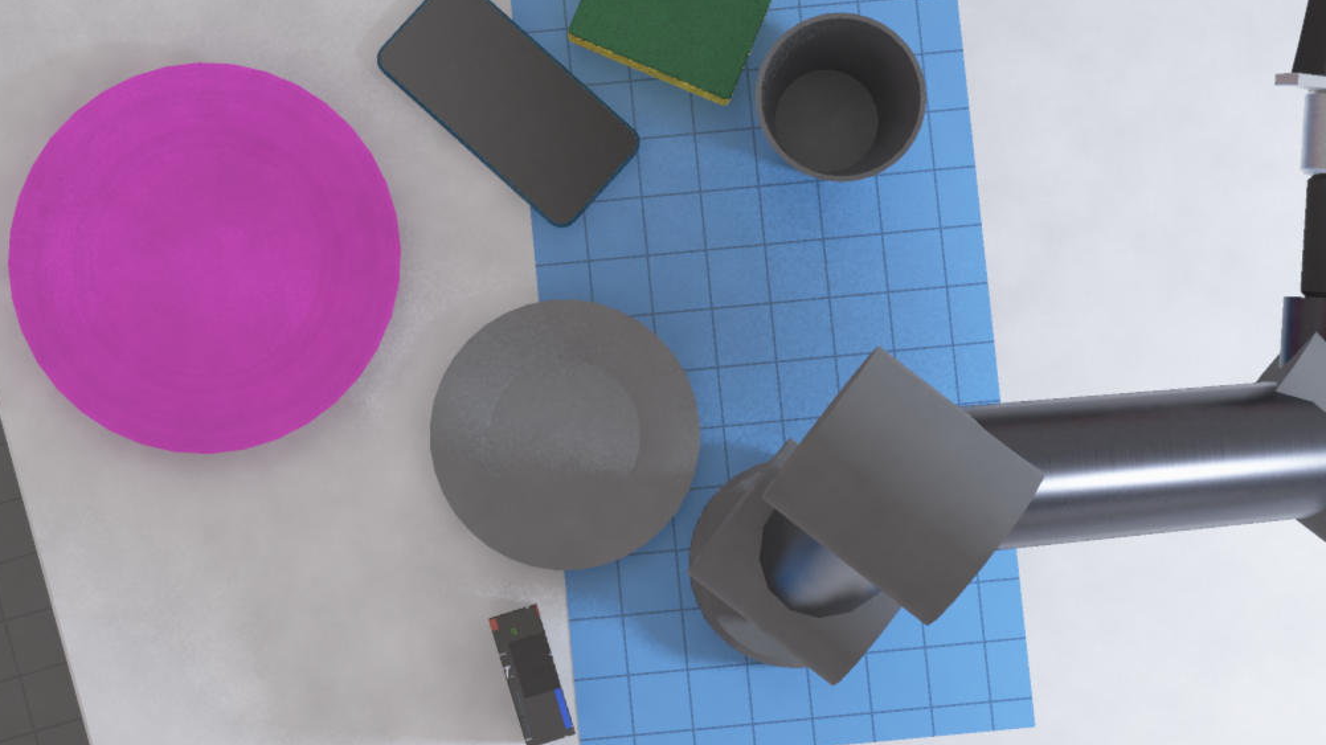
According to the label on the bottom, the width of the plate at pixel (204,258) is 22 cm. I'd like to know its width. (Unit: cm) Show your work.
True size: about 22.0 cm, as given
There's nothing to calculate: the width is 22.0 cm.
